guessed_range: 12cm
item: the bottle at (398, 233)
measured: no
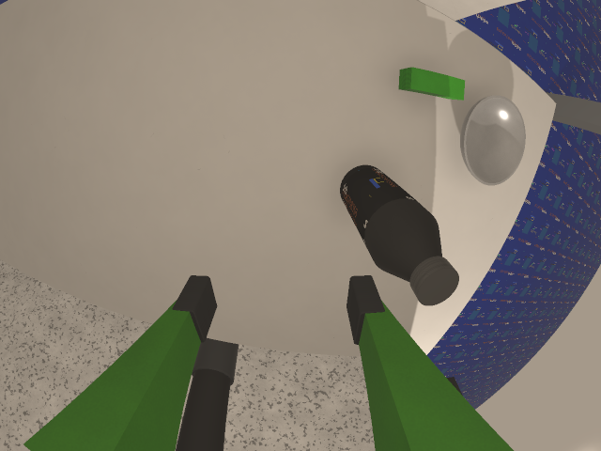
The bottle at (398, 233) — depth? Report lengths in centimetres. ~16.8 centimeters.
